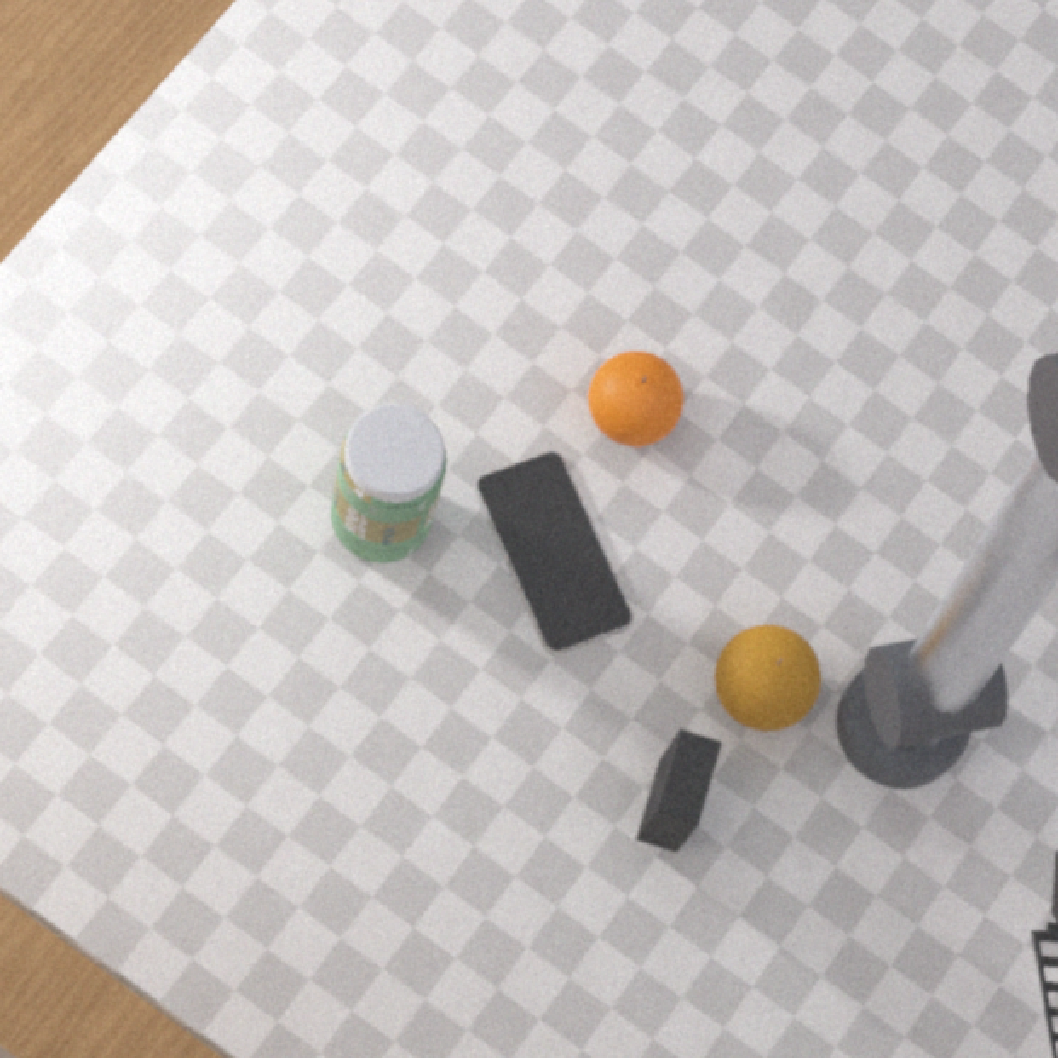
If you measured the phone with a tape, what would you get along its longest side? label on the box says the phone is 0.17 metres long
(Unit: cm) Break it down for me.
Real size ≈ 17.0 cm (from the question)
There's nothing to calculate: the length is 17.0 cm.
